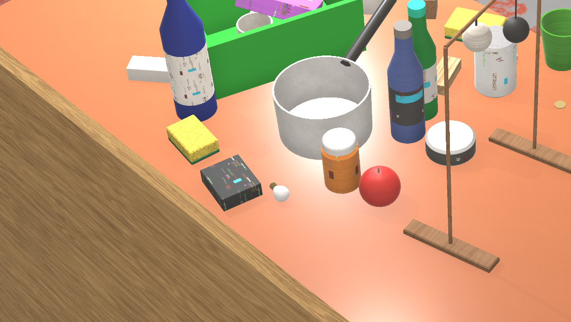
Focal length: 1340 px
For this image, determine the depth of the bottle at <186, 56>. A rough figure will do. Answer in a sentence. Relative to the camera, the bottle at <186, 56> sits at a depth of 2.3 meters.
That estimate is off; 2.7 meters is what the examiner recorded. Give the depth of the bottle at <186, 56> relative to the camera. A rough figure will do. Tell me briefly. The bottle at <186, 56> is at a depth of 2.7 meters.
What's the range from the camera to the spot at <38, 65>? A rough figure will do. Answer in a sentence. Measured from the camera, the spot at <38, 65> is 3 meters away.
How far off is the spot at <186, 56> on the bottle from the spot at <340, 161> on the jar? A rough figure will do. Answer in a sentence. The Euclidean distance from the spot at <340, 161> on the jar to the spot at <186, 56> on the bottle measures 0.4 meters.
